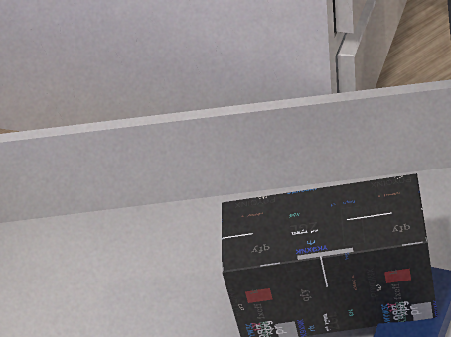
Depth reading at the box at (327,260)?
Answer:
Around 819mm
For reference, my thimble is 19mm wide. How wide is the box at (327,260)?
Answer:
Around 124mm
